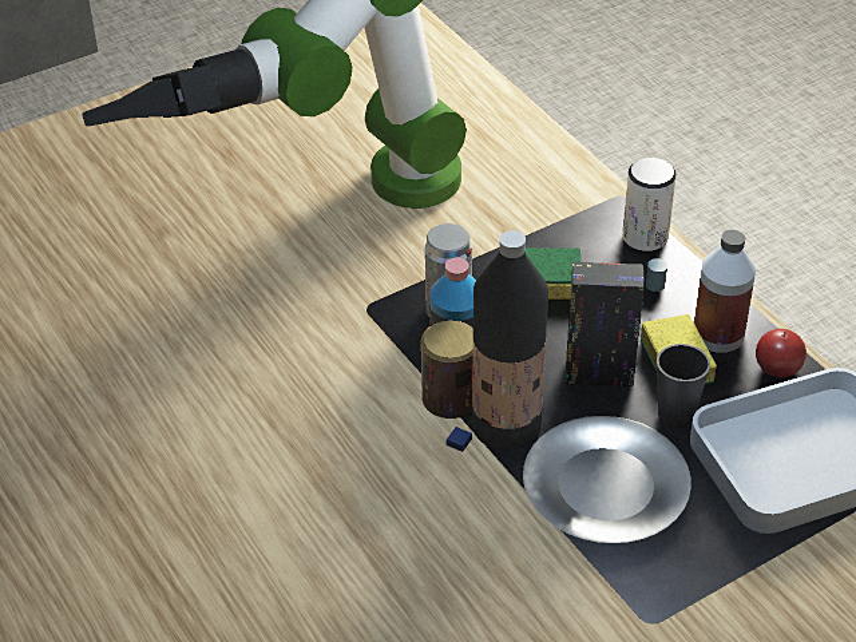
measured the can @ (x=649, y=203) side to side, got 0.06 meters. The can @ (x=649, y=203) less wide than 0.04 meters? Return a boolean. false
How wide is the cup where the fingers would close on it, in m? 0.05
